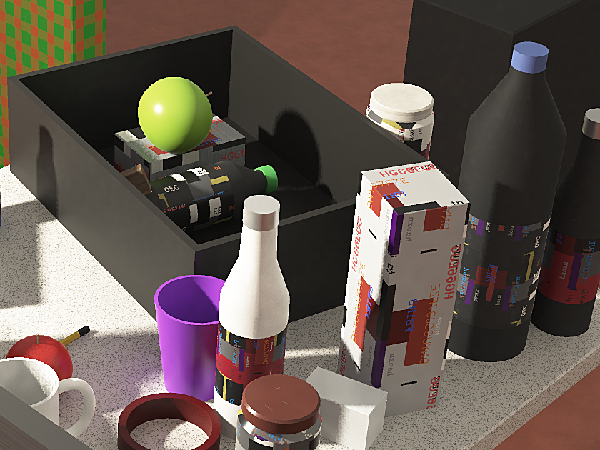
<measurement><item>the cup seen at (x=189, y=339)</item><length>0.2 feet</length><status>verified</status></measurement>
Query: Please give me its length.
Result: 0.2 feet
